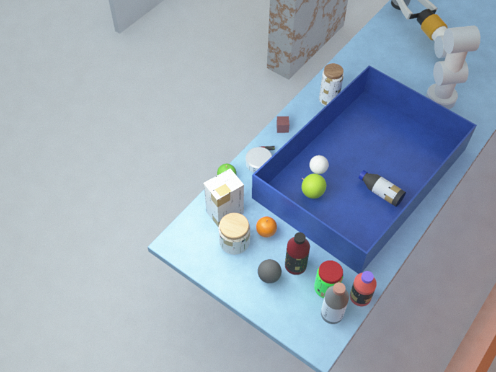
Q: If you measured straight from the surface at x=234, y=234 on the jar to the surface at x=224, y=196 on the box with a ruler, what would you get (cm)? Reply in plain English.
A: The distance is about 11 cm.
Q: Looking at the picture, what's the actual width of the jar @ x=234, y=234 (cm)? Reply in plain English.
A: Approximately 8 cm.
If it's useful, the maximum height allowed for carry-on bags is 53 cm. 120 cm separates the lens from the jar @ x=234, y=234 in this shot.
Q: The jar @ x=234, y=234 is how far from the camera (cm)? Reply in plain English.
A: I'll go with the given 120 cm.
